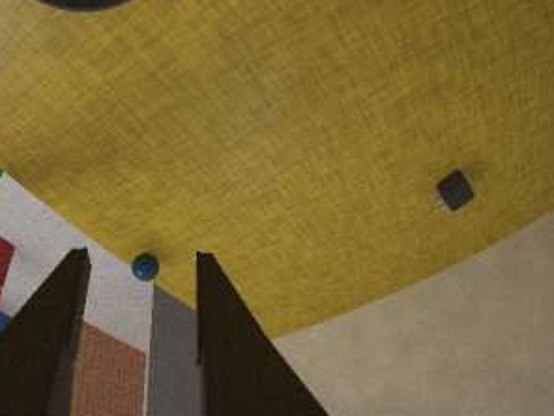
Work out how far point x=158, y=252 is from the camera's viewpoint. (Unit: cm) 58 cm
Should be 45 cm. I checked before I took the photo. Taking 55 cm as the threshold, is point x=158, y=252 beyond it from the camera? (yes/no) No
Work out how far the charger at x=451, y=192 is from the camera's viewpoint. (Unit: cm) 42 cm
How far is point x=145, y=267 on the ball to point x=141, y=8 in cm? 27 cm
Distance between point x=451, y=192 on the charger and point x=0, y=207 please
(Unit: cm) 129 cm
